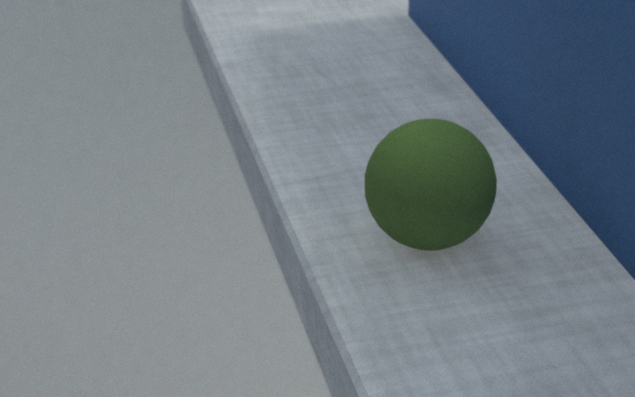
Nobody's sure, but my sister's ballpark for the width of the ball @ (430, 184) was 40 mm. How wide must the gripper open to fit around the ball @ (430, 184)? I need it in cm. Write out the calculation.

Distance ~ 32.8 cm
Opposite edges: (364, 184), (496, 184)
Size in pixels = 496 - 364 = 132 px
Focal length ~ 1040 px
Actual size = distance * size in pixels / focal length = 32.8 * 132 / 1040 = 4.2 cm
